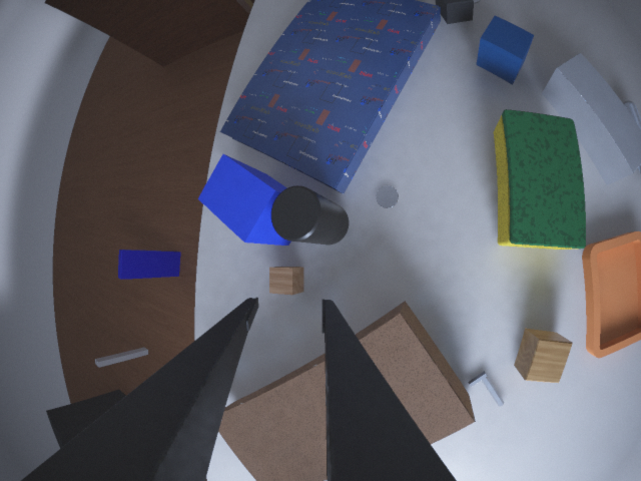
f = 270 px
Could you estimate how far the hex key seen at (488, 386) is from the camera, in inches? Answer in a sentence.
The hex key seen at (488, 386) is at a depth of 6.5in.
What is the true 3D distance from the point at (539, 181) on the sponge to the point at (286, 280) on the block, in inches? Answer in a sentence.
The distance from the point at (539, 181) on the sponge to the point at (286, 280) on the block is 7.8in.
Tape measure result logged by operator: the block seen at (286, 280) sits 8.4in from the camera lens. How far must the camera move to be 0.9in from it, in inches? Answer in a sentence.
That would be 7.5in.
